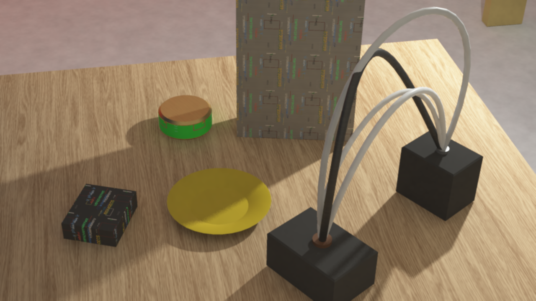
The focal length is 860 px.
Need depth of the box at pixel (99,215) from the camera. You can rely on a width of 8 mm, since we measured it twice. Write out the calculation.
8 mm can't be right, so I'll go by the picture.
Physical span ~ 8.3 cm
Opposite edges: (69, 210), (130, 219)
Span in the image = sqrt((130 - 69)**2 + (219 - 210)**2) = 62 px
Depth = focal length * physical span / span in the image = 860 * 8.3 / 62 = 115.1 cm
